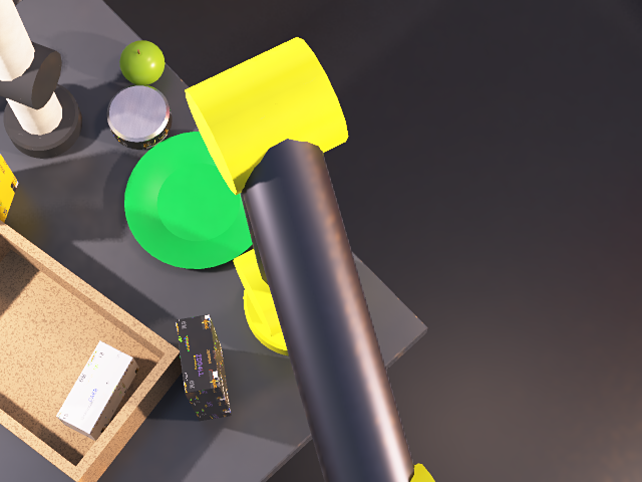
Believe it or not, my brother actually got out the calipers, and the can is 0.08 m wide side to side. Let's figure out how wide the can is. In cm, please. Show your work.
Physical size ≈ 8.0 cm (your figure)
There's nothing to calculate: the width is 8.0 cm.
